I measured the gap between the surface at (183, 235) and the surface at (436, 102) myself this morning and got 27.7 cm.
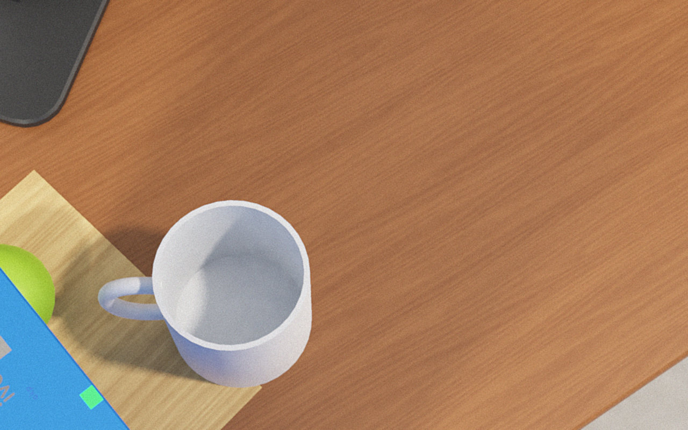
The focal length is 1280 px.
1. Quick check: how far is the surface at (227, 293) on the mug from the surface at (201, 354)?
11.3 cm
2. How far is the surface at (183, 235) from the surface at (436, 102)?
27.7 cm
